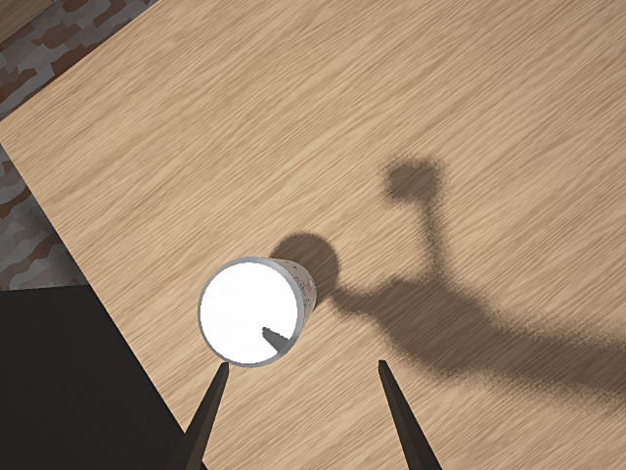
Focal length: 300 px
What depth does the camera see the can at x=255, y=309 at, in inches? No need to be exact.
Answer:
Maybe 7 inches.
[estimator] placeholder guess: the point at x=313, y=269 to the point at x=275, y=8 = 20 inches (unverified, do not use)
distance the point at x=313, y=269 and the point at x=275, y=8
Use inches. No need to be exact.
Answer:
Approximately 11 inches.
